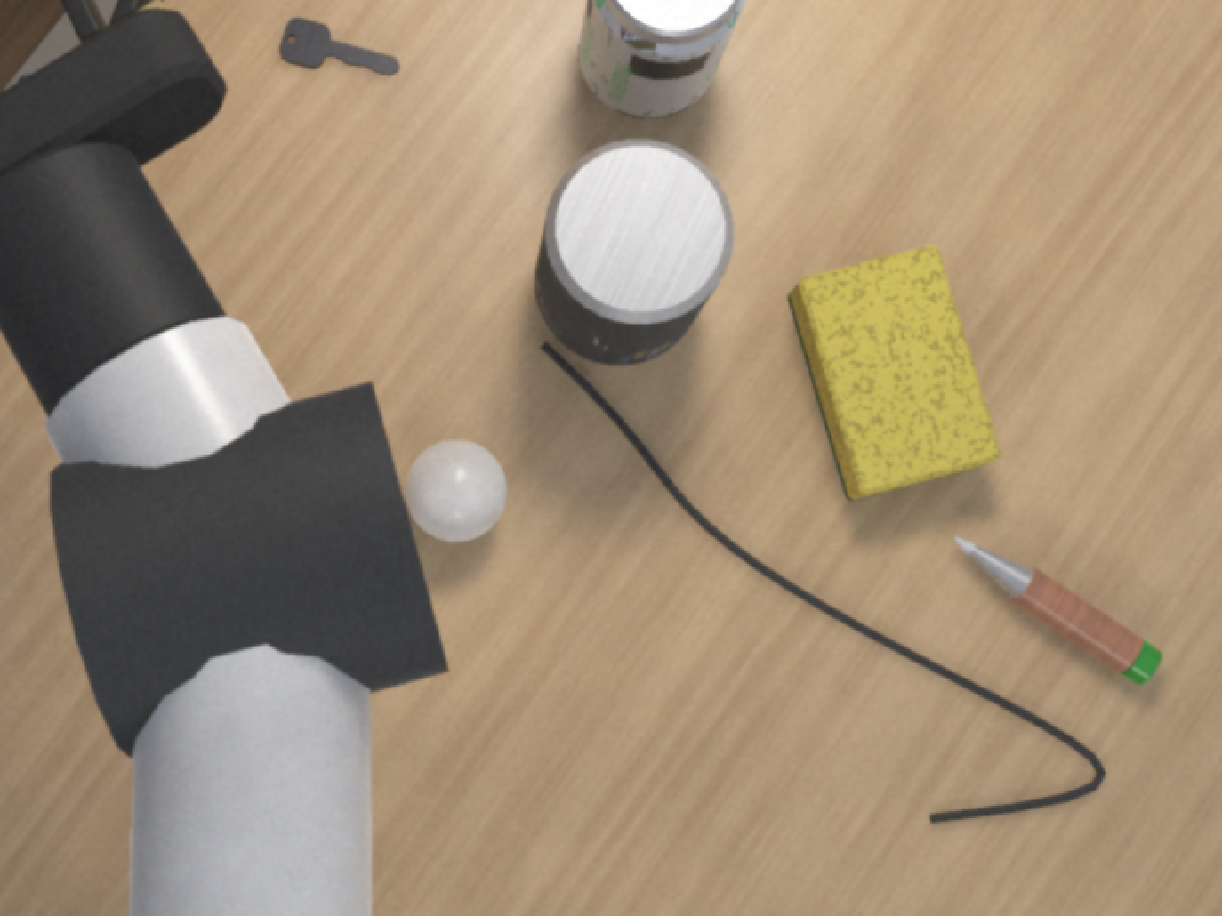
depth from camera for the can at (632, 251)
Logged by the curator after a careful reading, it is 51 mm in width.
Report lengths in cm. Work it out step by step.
True size = 5.1 cm (your figure)
Edges: (549, 204), (707, 298)
Size in the image = √((707 − 549)² + (298 − 204)²) = 184 px
Focal length ≈ 2020 px
Distance from the camera = focal length × true size ÷ size in the image = 2020 × 5.1 ÷ 184 = 56.0 cm
